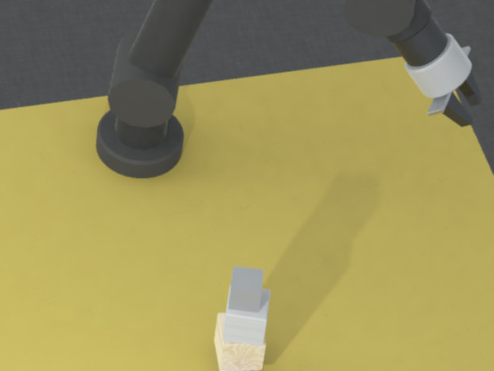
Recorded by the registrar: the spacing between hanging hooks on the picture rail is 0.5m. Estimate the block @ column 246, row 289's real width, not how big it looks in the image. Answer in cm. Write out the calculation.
Depth ≈ 390.9 cm
Endpoints: (230, 287), (261, 291)
Size in the image = √((261 - 230)² + (291 - 287)²) = 31 px
Focal length ≈ 3080 px
Real size = depth × size in the image / focal length = 390.9 × 31 / 3080 = 3.9 cm
